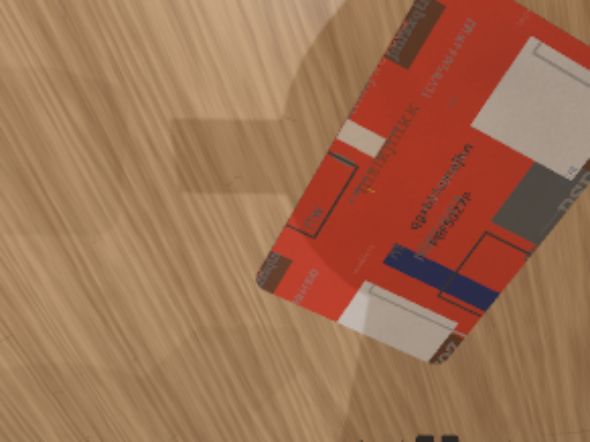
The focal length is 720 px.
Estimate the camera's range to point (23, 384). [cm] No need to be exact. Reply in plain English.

Roughly 20 centimeters.

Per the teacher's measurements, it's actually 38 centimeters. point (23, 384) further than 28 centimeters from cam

Yes

